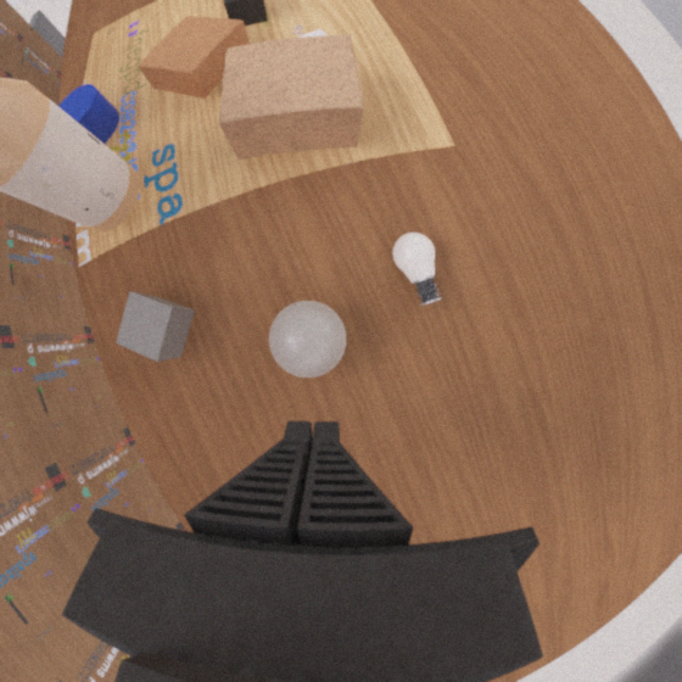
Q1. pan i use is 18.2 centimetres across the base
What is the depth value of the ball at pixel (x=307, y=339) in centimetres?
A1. about 14.9 centimetres

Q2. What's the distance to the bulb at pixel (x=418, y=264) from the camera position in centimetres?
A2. about 16.9 centimetres

